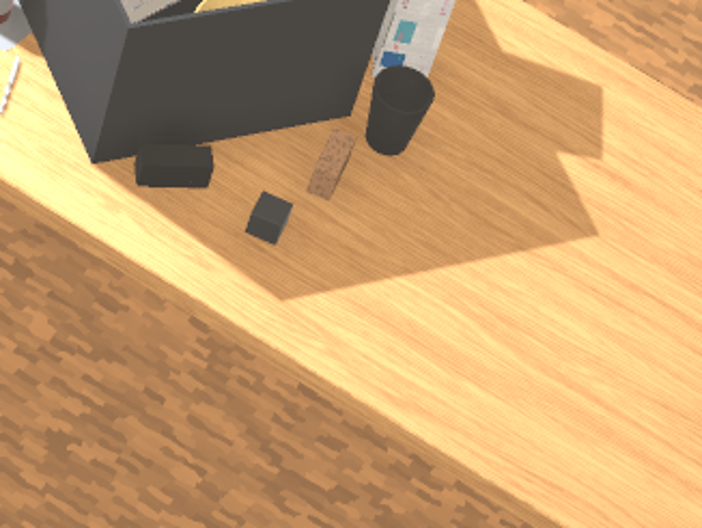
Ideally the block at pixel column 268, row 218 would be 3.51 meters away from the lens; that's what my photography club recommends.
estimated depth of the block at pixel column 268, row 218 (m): 4
